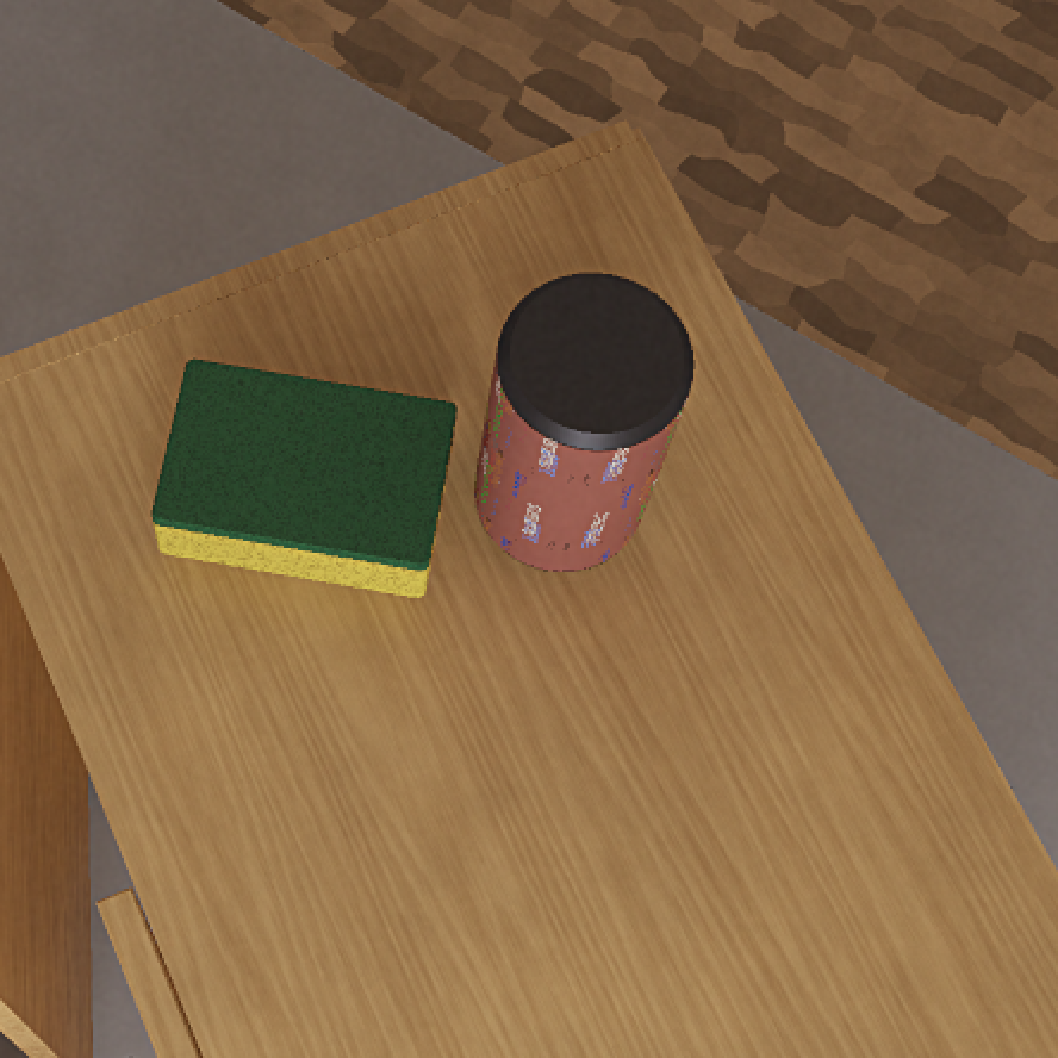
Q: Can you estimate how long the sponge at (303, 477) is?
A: Approximately 0.105 m.
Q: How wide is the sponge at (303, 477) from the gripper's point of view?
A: Approximately 0.074 m.
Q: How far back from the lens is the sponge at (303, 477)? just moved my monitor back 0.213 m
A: Approximately 0.751 m.
